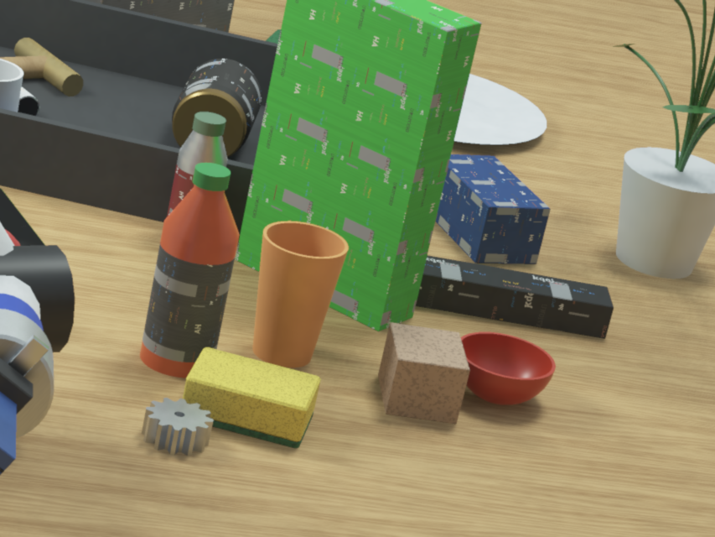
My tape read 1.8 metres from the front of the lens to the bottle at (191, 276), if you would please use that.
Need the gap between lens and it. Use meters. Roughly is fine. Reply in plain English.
The camera is 1.8 metres from the bottle at (191, 276).
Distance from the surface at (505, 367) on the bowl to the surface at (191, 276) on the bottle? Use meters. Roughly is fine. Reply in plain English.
Straight line: 0.3 metres.
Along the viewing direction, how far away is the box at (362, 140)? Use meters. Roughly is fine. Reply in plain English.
2 metres.
